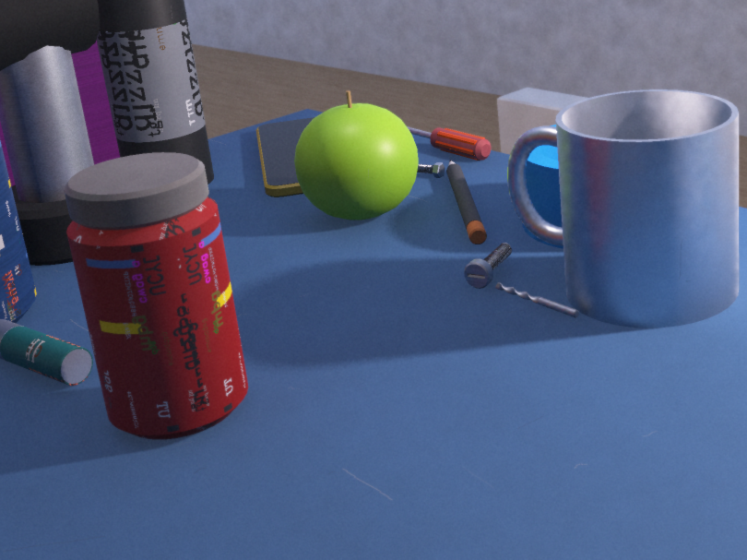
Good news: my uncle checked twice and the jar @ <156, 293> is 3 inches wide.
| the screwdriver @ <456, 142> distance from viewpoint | 42 inches |
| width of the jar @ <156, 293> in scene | 3 inches |
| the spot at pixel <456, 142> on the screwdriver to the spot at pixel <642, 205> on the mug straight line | 16 inches |
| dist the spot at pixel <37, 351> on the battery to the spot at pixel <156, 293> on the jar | 6 inches |
